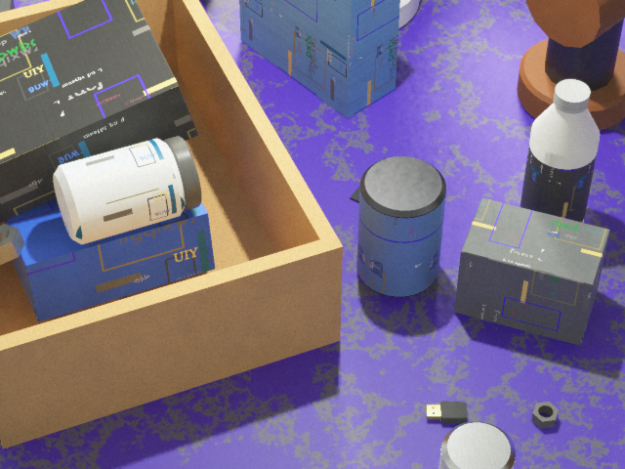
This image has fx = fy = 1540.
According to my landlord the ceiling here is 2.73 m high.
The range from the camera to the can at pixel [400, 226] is 1.3 m.
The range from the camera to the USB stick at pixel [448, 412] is 1.27 m.
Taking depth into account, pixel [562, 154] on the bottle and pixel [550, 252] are 0.09 m apart.
